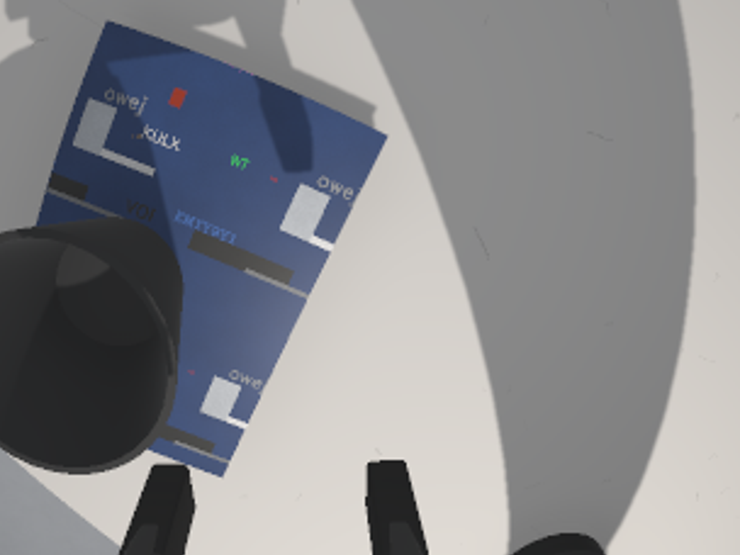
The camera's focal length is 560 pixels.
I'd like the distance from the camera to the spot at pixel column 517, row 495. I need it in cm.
I'd estimate 31.1cm.
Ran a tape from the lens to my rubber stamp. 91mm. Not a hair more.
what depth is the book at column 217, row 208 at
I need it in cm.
It's 22.4cm away.
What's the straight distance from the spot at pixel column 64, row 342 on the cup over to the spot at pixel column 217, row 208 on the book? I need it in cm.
Approximately 8.8cm.
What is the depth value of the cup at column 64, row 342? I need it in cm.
I'd estimate 21.5cm.
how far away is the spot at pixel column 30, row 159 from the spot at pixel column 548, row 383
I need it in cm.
Roughly 28.3cm.
